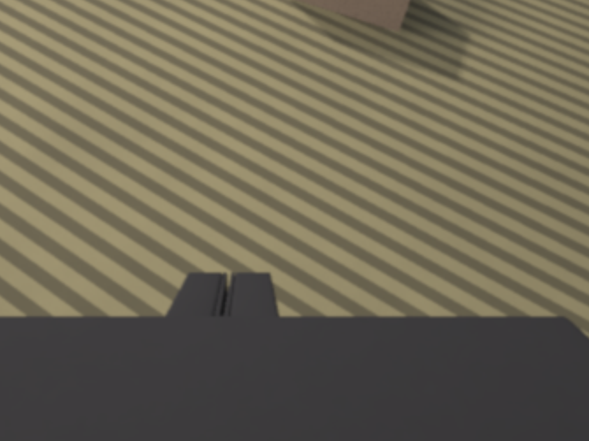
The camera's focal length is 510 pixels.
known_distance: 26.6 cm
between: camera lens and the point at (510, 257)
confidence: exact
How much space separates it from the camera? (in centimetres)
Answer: 26.6 cm
